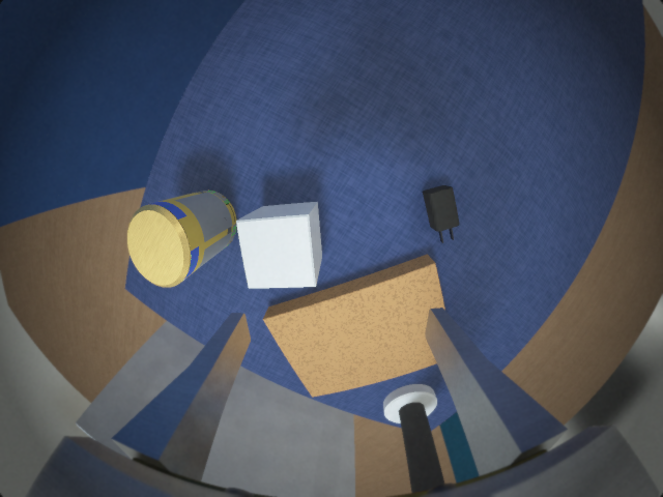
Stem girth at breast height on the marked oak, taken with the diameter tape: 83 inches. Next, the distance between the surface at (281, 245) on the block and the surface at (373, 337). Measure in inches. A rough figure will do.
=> 6
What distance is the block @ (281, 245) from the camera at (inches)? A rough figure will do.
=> 8
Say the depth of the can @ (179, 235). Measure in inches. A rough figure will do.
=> 7
